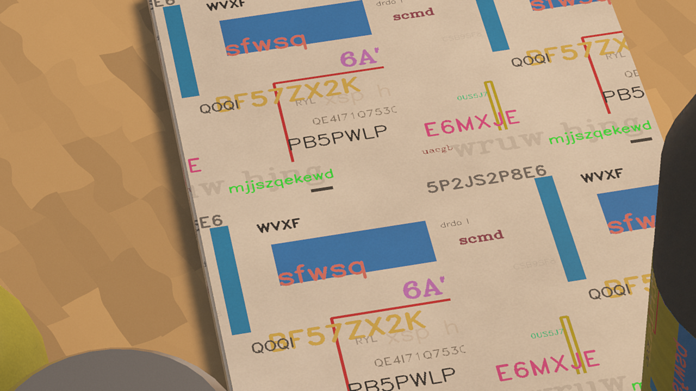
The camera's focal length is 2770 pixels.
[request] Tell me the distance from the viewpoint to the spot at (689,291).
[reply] ~701 mm.
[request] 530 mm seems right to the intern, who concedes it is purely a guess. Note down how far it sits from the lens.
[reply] ~701 mm.
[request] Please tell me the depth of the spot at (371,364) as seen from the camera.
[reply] ~889 mm.
